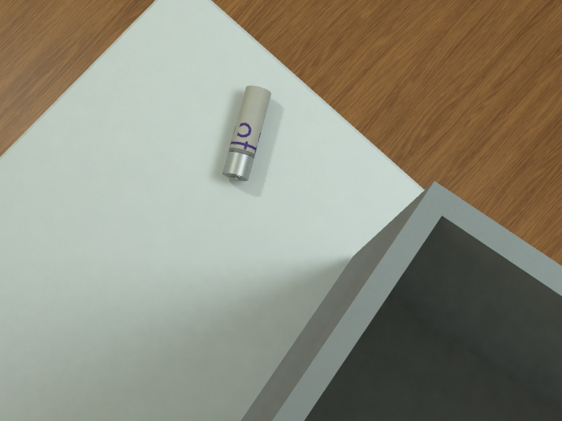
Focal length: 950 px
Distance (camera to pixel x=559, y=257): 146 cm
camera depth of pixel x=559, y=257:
146 cm
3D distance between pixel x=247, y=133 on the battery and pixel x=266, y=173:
3 cm
